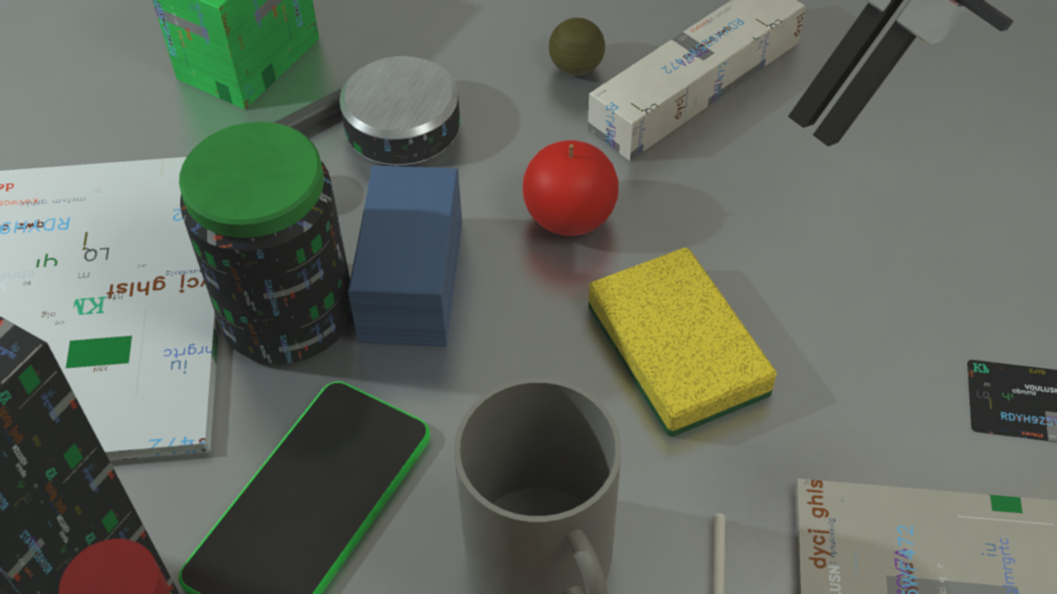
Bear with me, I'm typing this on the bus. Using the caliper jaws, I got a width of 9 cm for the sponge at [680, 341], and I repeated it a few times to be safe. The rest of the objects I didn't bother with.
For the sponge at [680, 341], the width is 9 cm.
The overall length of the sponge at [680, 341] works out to 13.3 cm.
